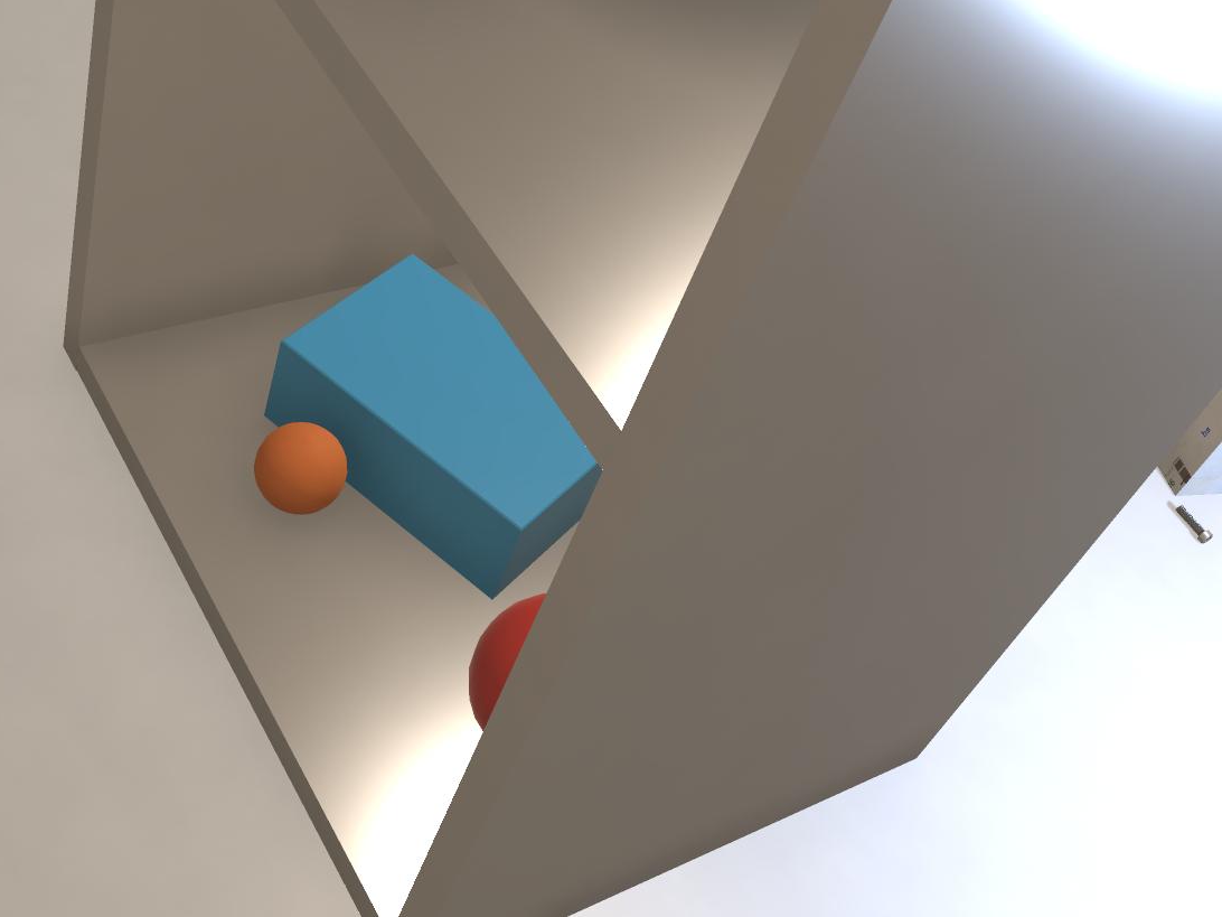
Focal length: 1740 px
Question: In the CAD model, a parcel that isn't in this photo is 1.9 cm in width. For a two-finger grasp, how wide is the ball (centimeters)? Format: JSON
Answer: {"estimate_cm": 4.1}

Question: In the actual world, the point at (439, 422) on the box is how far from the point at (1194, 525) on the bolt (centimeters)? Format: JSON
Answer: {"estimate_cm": 46.4}

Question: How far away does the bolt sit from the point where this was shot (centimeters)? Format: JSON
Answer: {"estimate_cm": 98.5}

